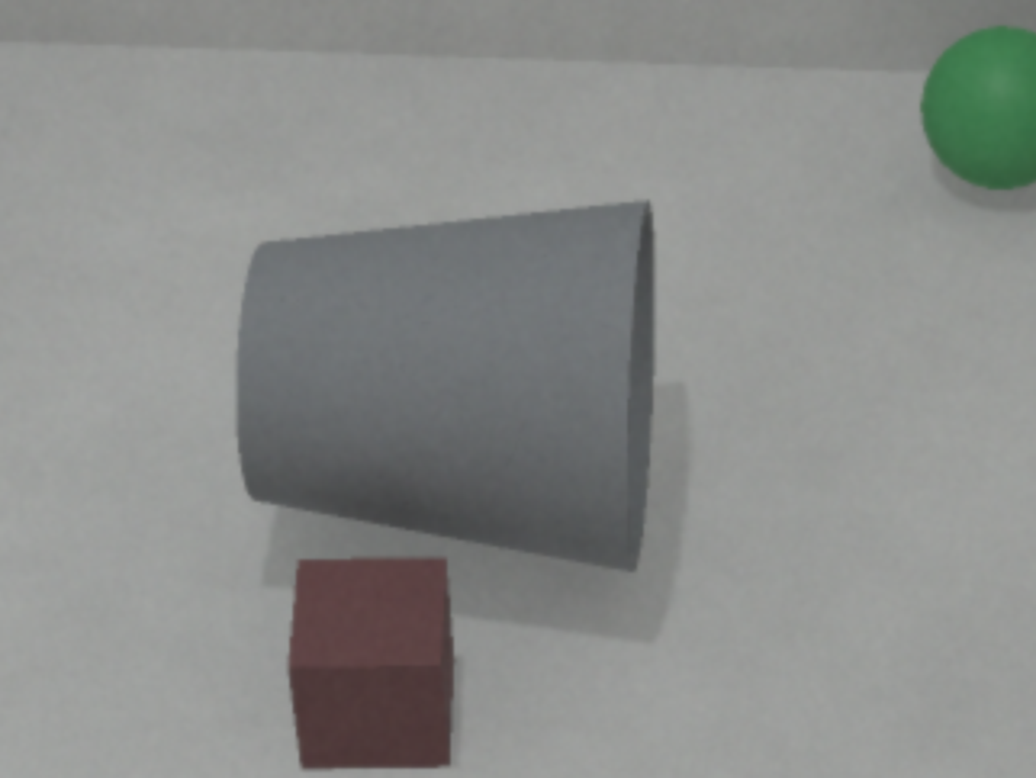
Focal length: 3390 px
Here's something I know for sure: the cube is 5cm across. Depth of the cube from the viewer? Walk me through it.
True span = 5.0 cm (from the question)
Edge pixels: (287, 662), (452, 662)
Span in pixels = 452 - 287 = 165 px
Depth = focal length · true span / span in pixels = 3390 · 5.0 / 165 = 102.7 cm
